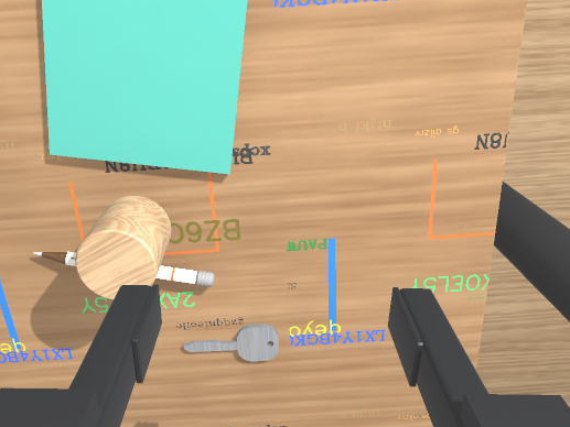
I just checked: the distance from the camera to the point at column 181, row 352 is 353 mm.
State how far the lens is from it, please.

353 mm.

